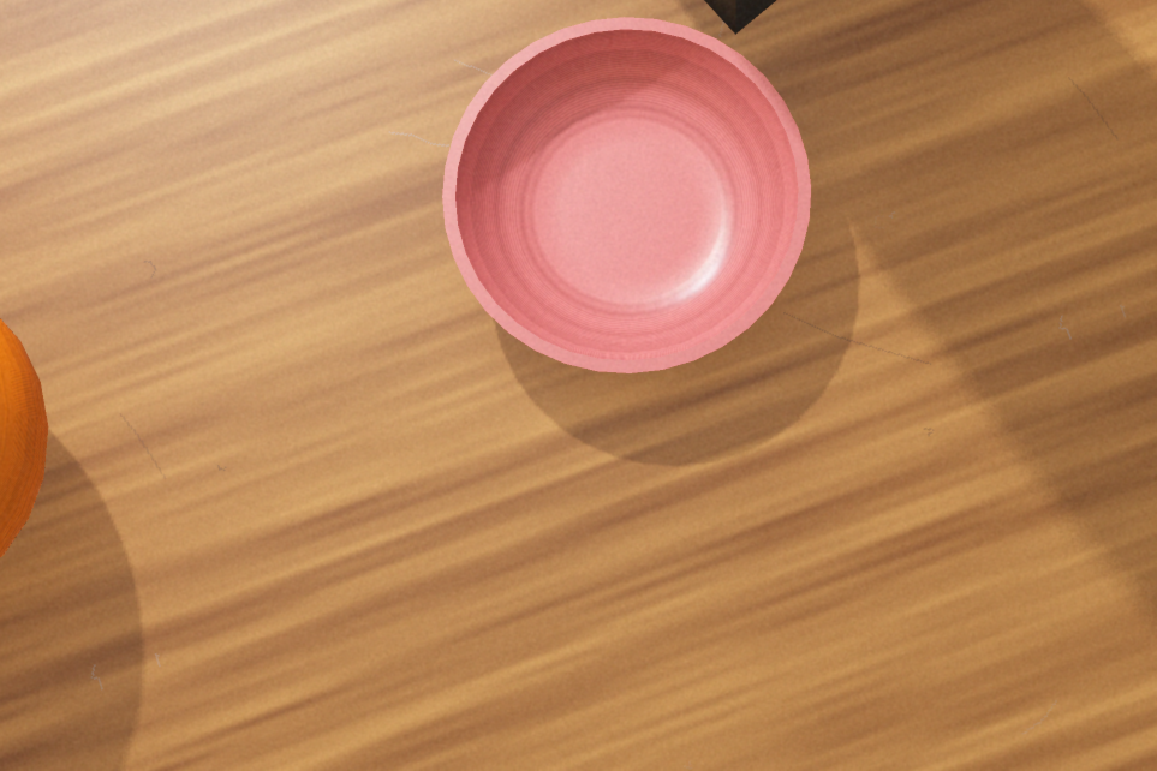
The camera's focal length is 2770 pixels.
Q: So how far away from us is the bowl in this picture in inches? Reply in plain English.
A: 26in.
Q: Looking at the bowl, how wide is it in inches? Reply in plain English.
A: Looks like 3.4in.
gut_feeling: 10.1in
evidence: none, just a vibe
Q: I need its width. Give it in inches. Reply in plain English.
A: Somewhere near 3.4in.
